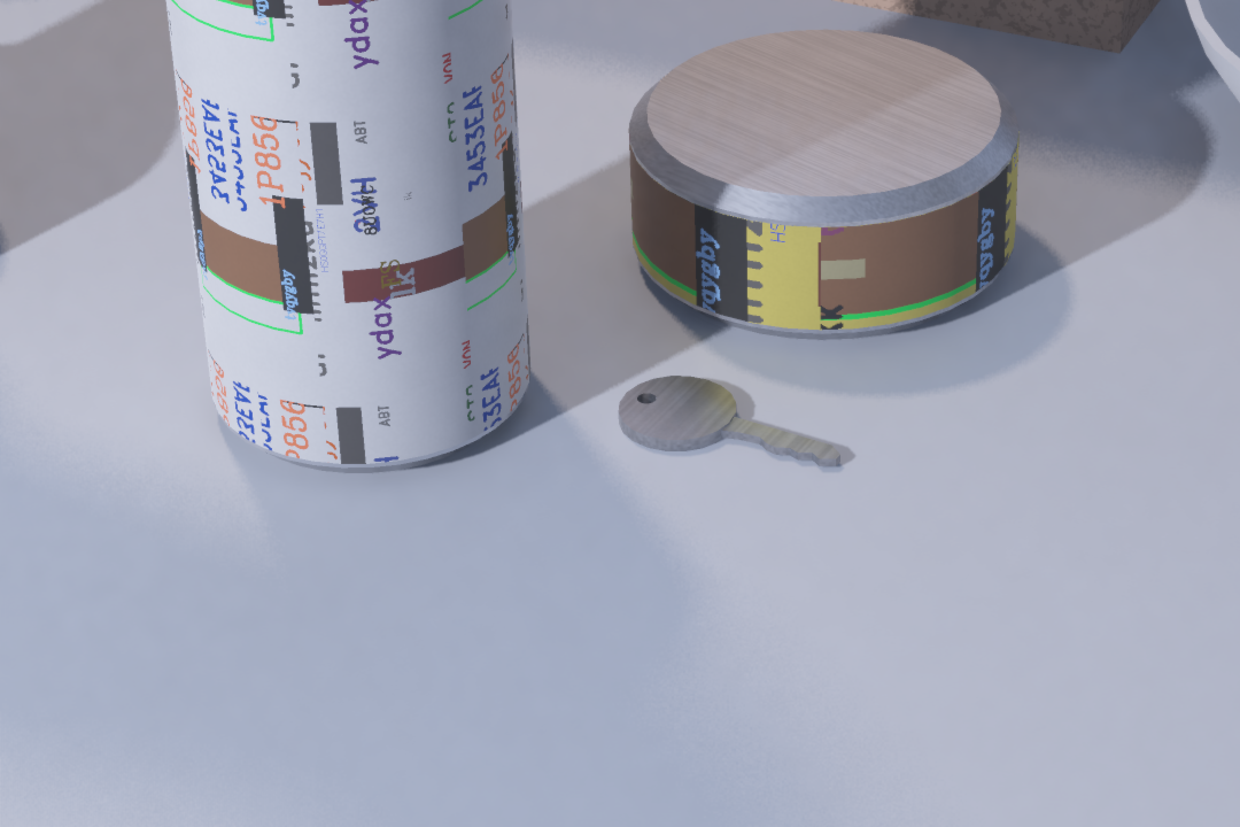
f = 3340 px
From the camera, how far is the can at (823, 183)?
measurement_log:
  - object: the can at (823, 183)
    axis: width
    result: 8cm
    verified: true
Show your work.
Actual size: about 8.0 cm (from the question)
Endpoints: (630, 184), (1016, 184)
Size in the image = 1016 - 630 = 386 px
Distance from the camera = focal length * actual size / size in the image = 3340 * 8.0 / 386 = 69.2 cm
